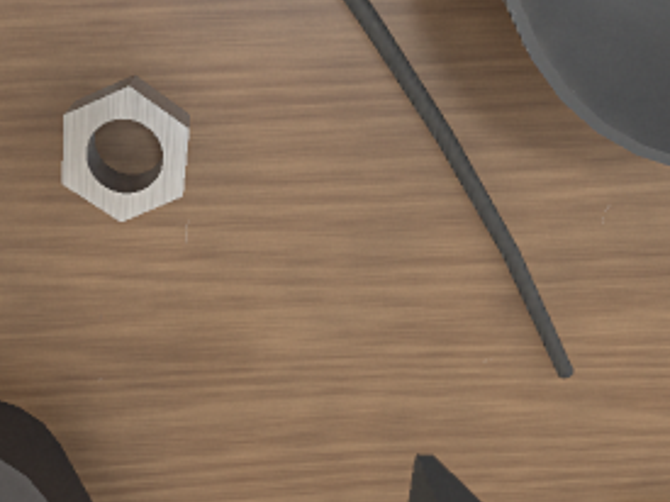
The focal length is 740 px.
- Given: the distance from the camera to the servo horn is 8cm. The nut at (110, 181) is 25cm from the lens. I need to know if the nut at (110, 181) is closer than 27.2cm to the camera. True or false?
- True
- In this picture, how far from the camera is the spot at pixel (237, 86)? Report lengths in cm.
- Around 25.9cm
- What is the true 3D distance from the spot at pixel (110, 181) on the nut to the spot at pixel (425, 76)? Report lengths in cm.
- Around 11.7cm
